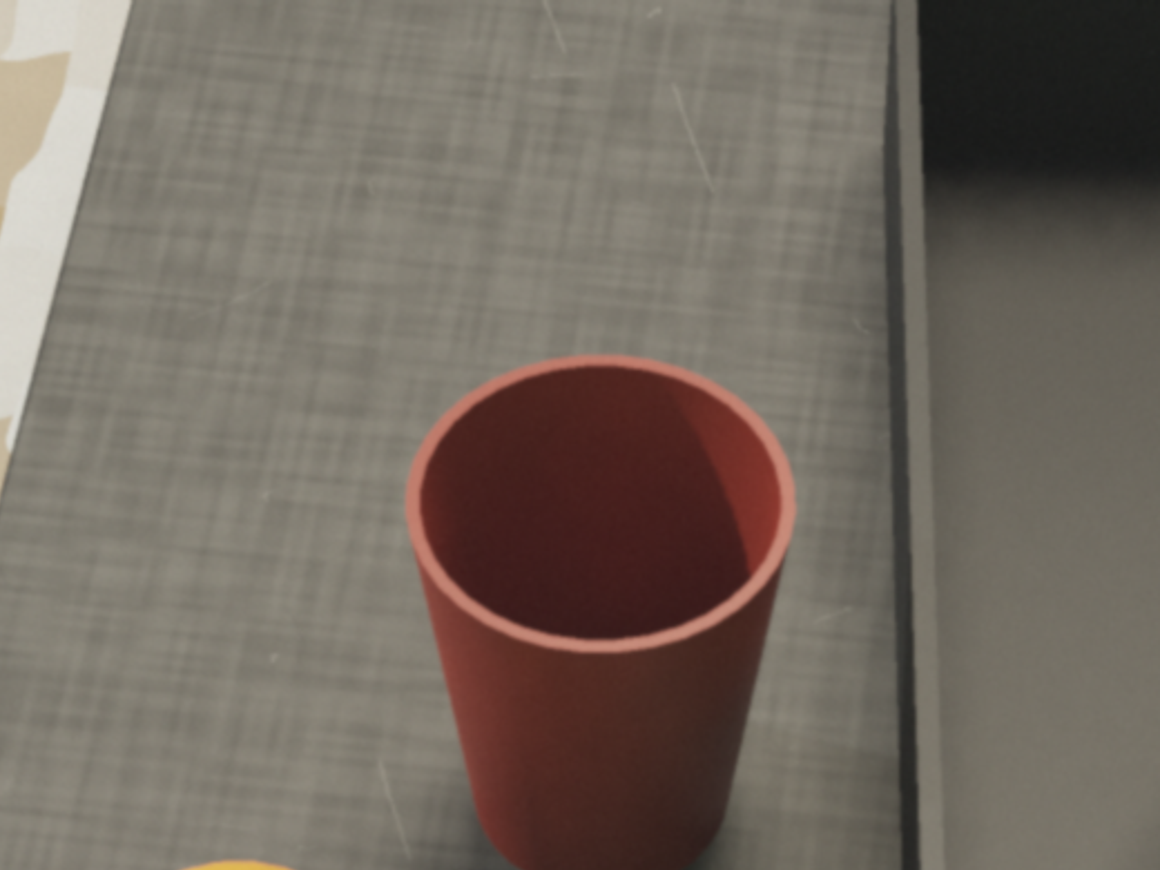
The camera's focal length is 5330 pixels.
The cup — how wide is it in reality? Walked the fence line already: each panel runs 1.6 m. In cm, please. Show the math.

Depth: about 120.4 cm
Endpoints: (421, 581), (758, 659)
Apparent size = sqrt((758 - 421)^2 + (659 - 581)^2) = 346 px
True size = depth * apparent size / focal length = 120.4 * 346 / 5330 = 7.8 cm
